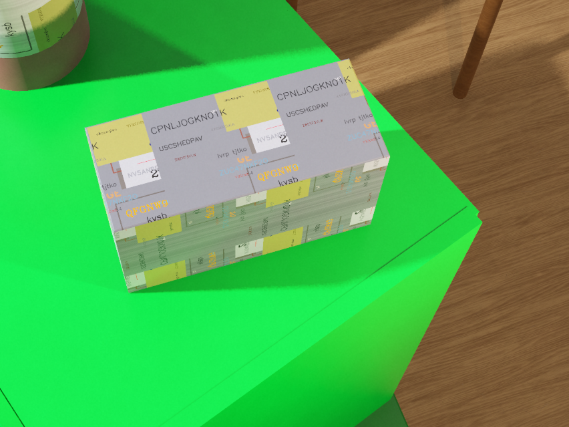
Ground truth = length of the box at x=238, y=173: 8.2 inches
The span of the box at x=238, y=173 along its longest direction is 8.2 inches.
